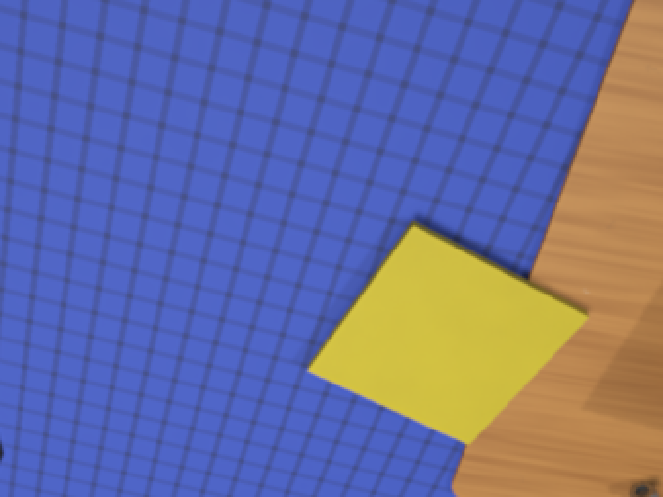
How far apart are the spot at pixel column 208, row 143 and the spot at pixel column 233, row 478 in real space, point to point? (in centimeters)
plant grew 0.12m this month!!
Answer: 18.2 centimeters
